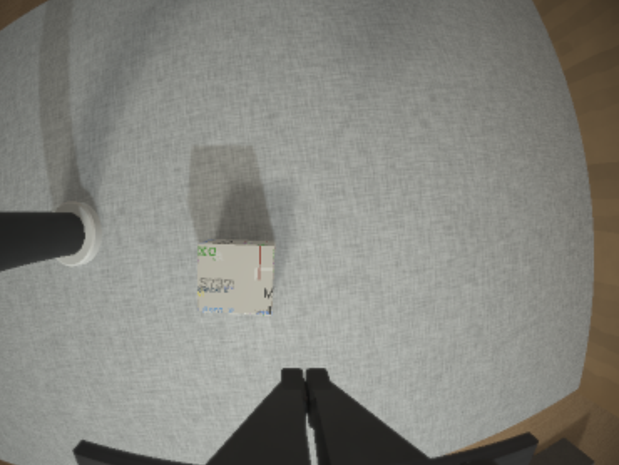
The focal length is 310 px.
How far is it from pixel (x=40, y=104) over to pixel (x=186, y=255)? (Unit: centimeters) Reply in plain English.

The segment joining pixel (x=40, y=104) and pixel (x=186, y=255) has a length of 36.5 cm.

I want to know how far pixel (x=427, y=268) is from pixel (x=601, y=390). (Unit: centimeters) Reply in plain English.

As the crow flies, pixel (x=427, y=268) to pixel (x=601, y=390) is 53.1 cm.

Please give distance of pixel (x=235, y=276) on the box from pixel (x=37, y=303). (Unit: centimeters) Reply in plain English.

A string stretched from pixel (x=235, y=276) on the box to pixel (x=37, y=303) would measure 35.7 cm.

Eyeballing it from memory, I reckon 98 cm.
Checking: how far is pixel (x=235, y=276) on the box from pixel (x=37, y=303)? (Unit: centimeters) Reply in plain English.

The straight-line distance between pixel (x=235, y=276) on the box and pixel (x=37, y=303) is 35.7 cm.

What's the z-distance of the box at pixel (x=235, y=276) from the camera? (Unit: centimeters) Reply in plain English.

In camera coordinates, the box at pixel (x=235, y=276) has a depth of 29 cm.

